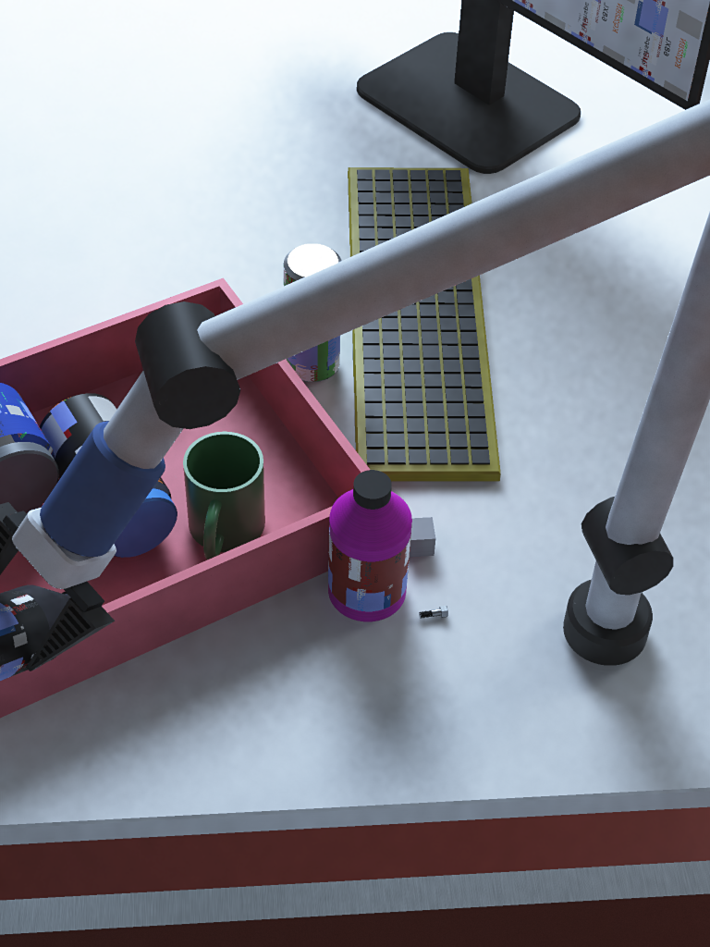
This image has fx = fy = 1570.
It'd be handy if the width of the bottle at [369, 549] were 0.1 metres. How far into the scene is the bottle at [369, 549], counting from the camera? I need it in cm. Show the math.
True size ≈ 6.5 cm
Edge pixels: (329, 544), (410, 546)
Size in the image = sqrt((410 - 329)^2 + (546 - 544)^2) = 81 px
Depth = focal length * true size / size in the image = 1570 * 6.5 / 81 = 126.0 cm
